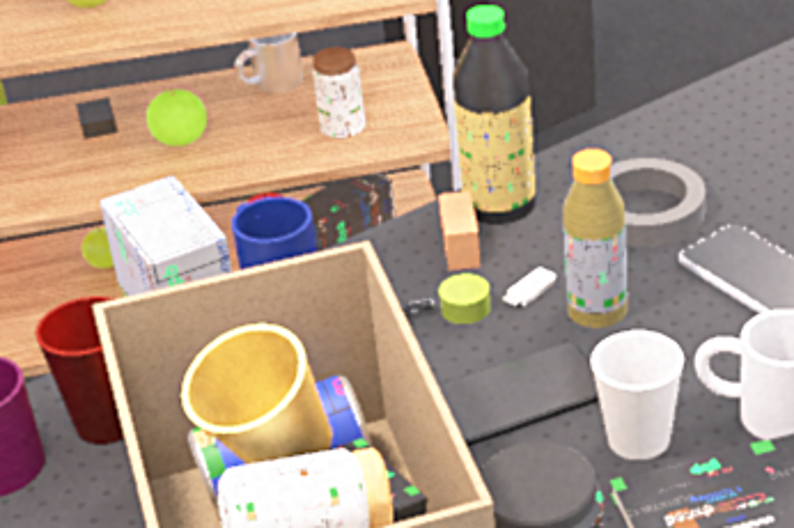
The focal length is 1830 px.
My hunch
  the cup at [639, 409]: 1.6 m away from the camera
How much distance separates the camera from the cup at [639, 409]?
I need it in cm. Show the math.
Real span ≈ 5.7 cm
Endpoints: (600, 396), (675, 396)
Apparent span = 675 - 600 = 75 px
Distance = focal length * real span / apparent span = 1830 * 5.7 / 75 = 139.1 cm
